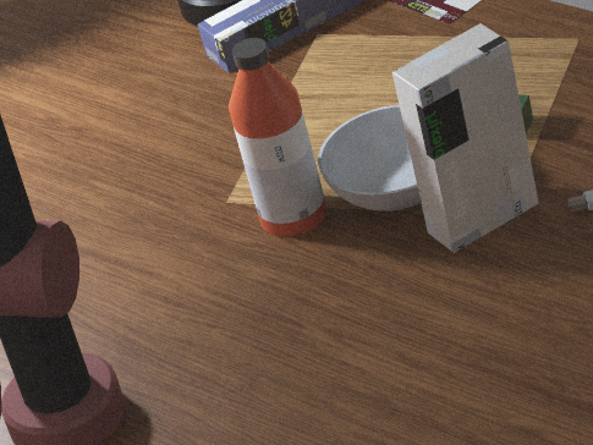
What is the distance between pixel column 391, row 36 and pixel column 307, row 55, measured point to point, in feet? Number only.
0.3
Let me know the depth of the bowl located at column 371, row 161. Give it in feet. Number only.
7.2
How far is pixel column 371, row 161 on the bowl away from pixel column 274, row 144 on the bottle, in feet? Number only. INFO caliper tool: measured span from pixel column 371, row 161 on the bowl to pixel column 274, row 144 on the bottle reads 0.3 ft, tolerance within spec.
0.3
